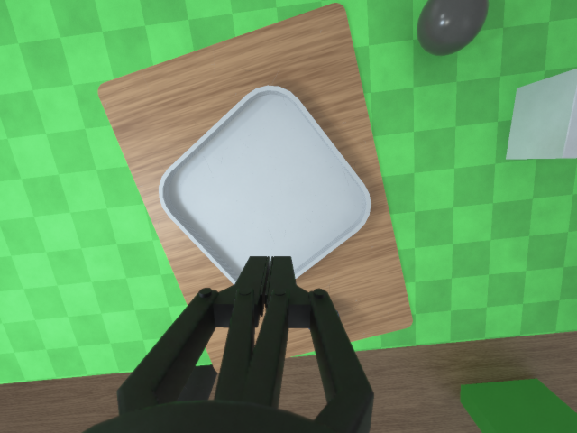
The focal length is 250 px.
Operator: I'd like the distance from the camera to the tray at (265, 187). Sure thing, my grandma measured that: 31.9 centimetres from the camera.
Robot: The depth is 31.9 centimetres.
